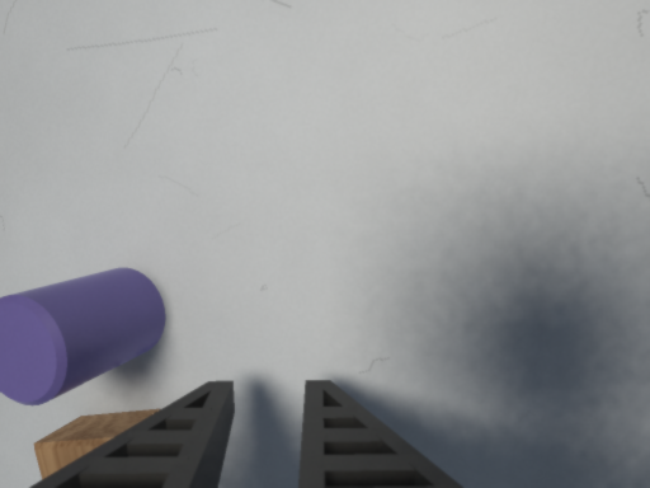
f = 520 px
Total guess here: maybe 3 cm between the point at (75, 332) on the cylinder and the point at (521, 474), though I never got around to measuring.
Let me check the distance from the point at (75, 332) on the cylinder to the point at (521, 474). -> Roughly 8.9 cm.
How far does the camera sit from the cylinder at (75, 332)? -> Maybe 9.7 cm.
